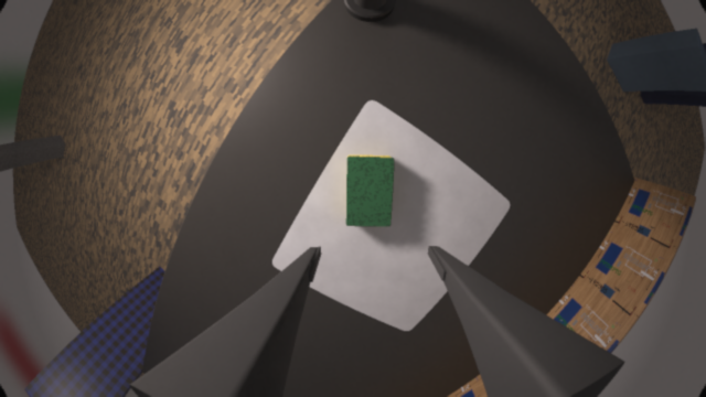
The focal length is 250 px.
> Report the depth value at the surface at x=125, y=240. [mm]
Close to 1246 millimetres.
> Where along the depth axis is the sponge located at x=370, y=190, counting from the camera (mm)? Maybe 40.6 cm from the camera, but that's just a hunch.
About 388 millimetres.
